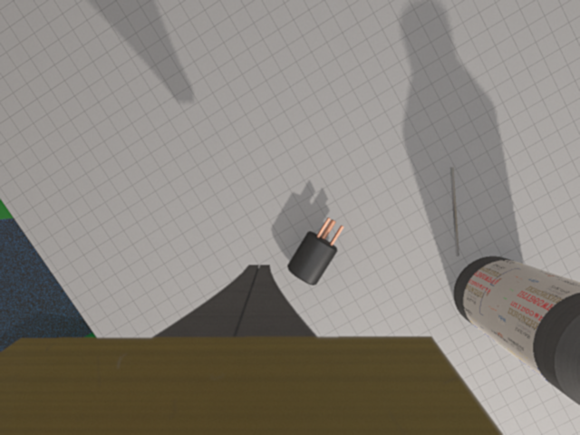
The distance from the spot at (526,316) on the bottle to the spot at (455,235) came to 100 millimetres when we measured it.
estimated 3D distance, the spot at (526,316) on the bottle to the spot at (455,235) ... 100 millimetres
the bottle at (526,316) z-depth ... 211 millimetres
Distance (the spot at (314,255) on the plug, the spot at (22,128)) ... 333 millimetres
